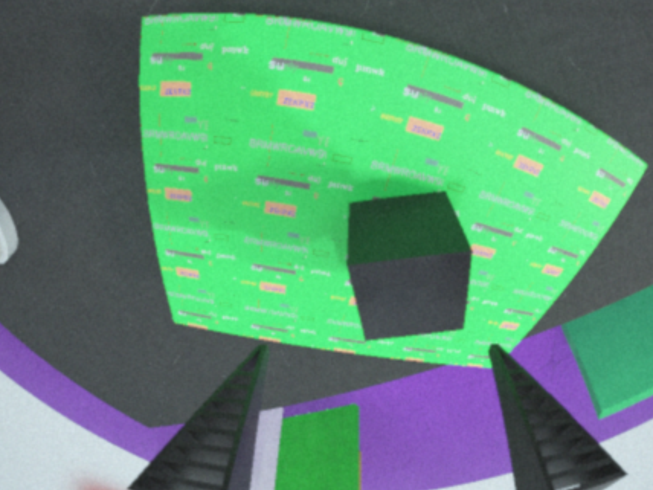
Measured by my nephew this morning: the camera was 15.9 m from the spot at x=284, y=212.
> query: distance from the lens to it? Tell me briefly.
I think there's been a mix-up: it looks like 15.9cm, not 15.9 m.
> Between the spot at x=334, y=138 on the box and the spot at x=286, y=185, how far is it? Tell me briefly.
Looks like 3.2cm.
